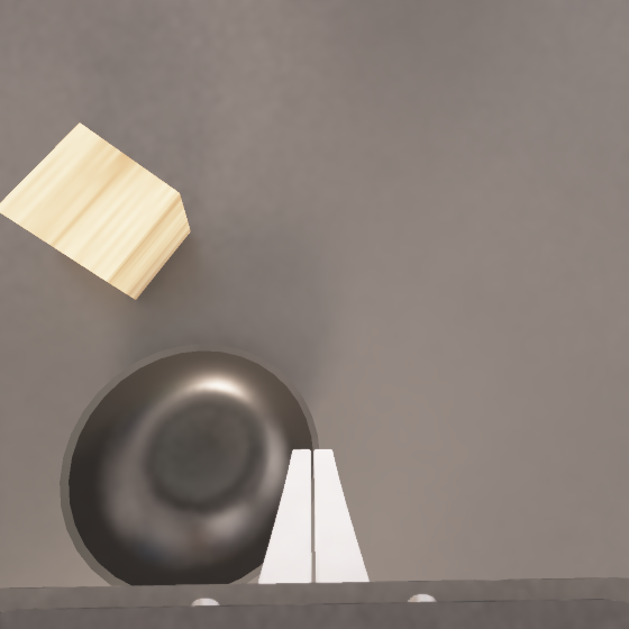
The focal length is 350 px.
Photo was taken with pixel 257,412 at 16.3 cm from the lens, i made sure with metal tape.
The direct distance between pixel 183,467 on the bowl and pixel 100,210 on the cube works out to 11 cm.
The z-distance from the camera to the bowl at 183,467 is 15.5 cm.
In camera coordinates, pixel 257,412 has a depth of 16.3 cm.
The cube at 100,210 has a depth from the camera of 12.4 cm.
